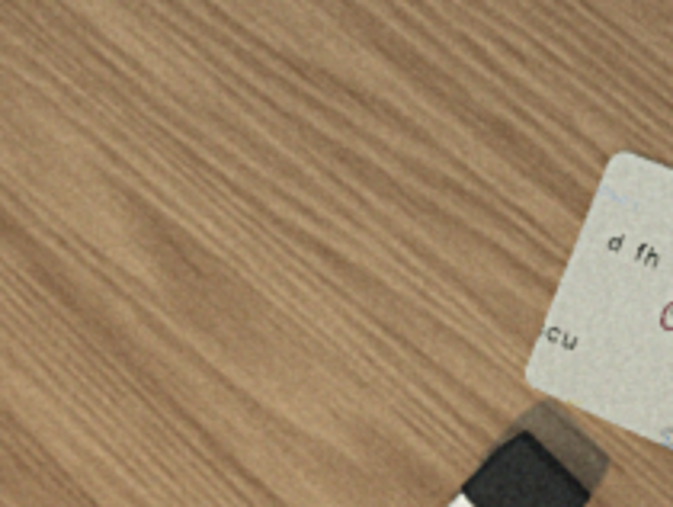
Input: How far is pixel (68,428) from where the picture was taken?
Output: Approx. 269 millimetres.
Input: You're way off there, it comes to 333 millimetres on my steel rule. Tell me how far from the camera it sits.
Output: 333 millimetres.
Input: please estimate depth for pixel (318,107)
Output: Approx. 296 millimetres.
